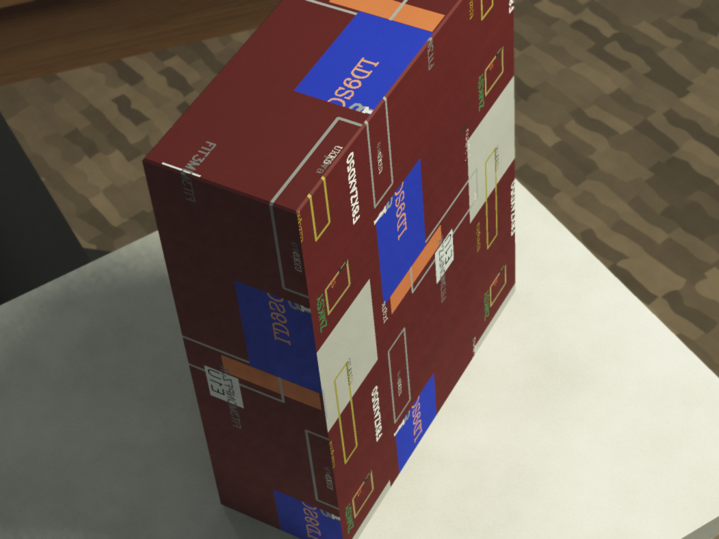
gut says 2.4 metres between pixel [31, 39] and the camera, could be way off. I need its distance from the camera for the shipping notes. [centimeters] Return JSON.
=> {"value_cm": 248.2}
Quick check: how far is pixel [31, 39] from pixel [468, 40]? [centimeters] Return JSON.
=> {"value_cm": 194.7}
